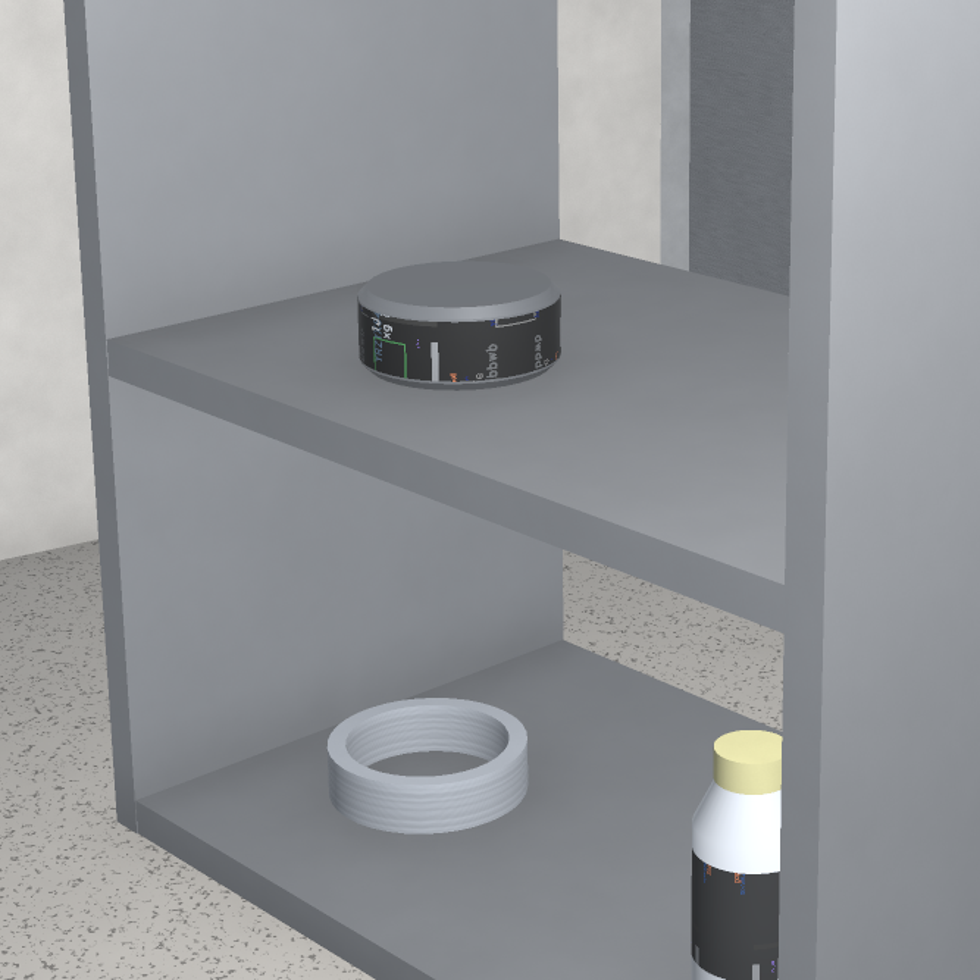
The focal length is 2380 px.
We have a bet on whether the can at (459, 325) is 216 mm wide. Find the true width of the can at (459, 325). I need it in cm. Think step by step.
Distance ≈ 98.1 cm
Edge pixels: (359, 326), (560, 326)
Size in the image = 560 − 359 = 201 px
True size = distance × size in the image ÷ focal length = 98.1 × 201 ÷ 2380 = 8.3 cm
